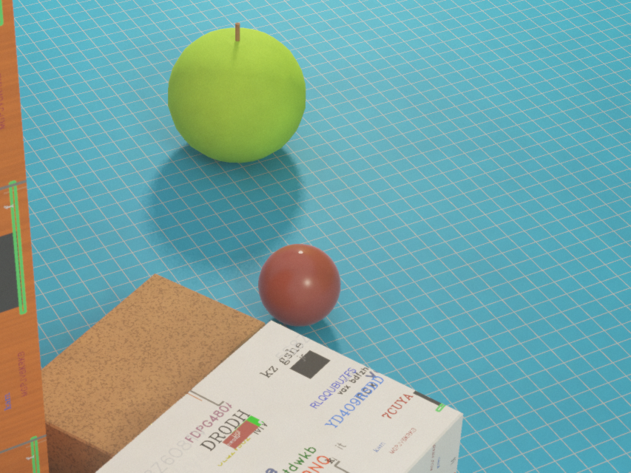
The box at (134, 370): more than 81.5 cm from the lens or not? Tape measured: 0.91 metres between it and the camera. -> yes
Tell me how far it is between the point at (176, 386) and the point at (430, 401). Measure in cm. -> ~13.4 cm
